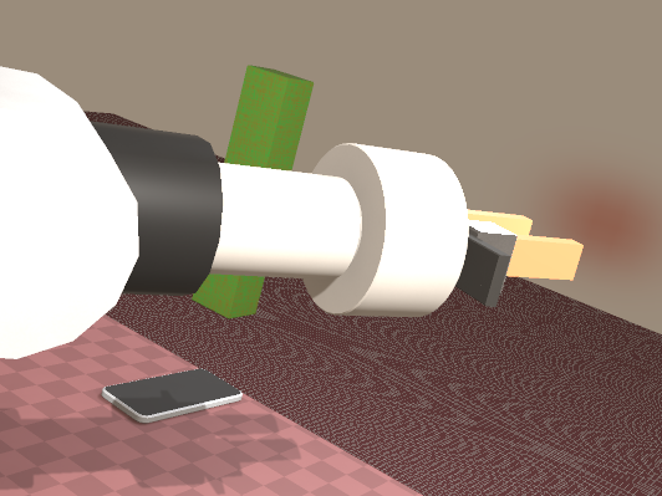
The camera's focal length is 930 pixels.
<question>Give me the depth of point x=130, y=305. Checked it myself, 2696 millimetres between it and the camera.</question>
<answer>2696 millimetres</answer>
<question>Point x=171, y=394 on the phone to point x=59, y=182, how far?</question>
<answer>Approx. 570 millimetres</answer>
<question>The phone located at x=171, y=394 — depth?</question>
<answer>Approx. 787 millimetres</answer>
